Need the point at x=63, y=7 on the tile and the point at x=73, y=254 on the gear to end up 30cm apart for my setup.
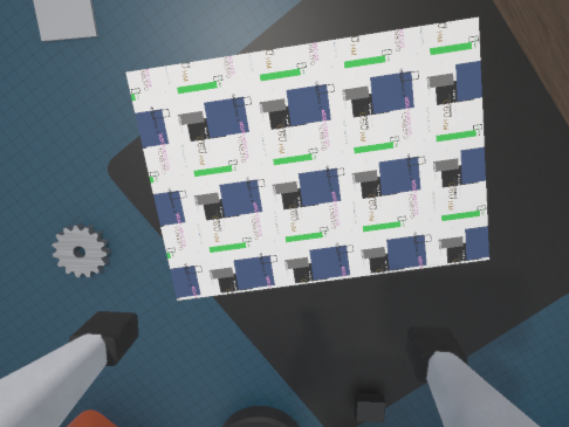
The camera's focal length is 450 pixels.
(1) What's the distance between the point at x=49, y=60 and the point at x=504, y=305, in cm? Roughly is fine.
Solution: 46cm.
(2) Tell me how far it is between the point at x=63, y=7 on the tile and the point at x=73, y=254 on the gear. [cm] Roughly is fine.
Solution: 21cm.
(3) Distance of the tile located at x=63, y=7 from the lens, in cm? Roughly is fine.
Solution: 38cm.
